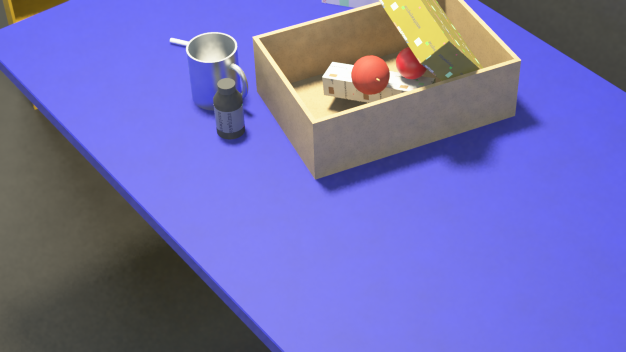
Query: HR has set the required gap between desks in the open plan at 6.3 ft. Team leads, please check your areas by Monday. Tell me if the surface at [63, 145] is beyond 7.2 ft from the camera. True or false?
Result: True.
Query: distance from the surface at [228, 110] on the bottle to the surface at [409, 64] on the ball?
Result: Roughly 1 ft.
